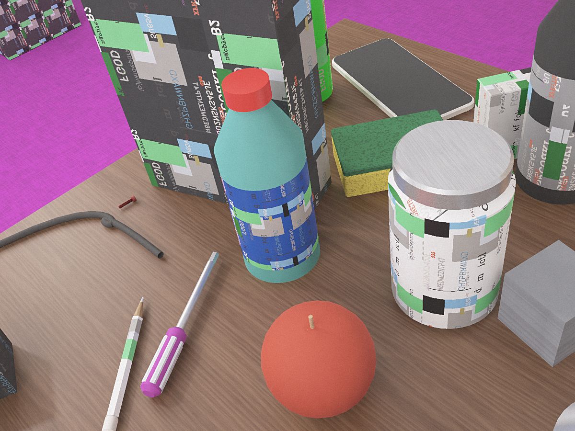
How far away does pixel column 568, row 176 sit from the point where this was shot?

It's 472 millimeters away.

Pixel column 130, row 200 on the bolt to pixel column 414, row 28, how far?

My estimate is 1679 millimeters.

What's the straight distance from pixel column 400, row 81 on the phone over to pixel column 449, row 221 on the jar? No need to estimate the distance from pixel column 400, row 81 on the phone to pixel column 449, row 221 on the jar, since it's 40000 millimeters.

That 40000 millimeters doesn't fit this picture. I'd estimate 320 millimeters.

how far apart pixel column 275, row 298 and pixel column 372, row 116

My estimate is 237 millimeters.

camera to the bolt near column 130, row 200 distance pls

Maybe 564 millimeters.

